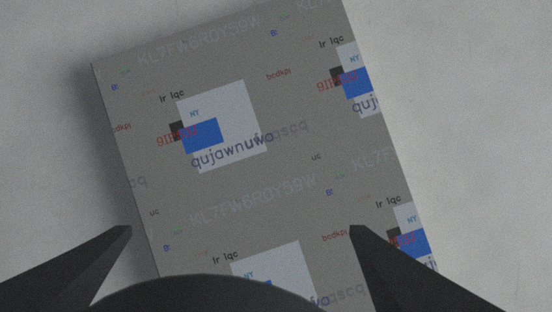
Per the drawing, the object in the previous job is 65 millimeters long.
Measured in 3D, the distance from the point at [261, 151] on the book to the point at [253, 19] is 81 millimeters.
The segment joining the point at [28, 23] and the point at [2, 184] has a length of 110 millimeters.
